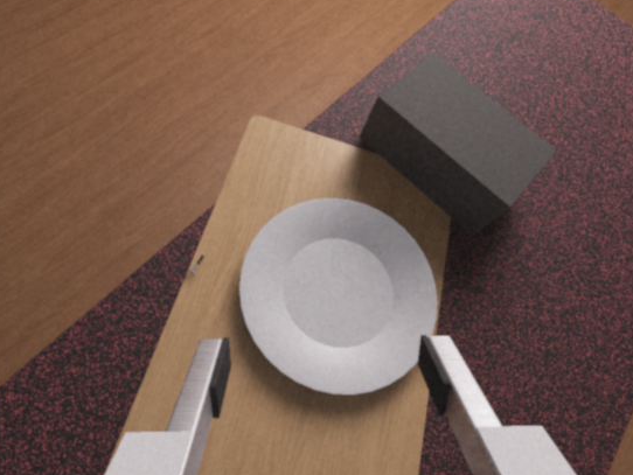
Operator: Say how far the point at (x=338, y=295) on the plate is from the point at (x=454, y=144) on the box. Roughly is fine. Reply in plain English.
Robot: Between the point at (x=338, y=295) on the plate and the point at (x=454, y=144) on the box, the distance is 23 centimetres.
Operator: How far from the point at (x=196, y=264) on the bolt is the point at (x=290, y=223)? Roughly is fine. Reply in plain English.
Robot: From the point at (x=196, y=264) on the bolt to the point at (x=290, y=223) it is 12 centimetres.
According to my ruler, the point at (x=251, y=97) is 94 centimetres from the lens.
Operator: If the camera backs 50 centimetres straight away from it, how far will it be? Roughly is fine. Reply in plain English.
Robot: That would be 144 centimetres.
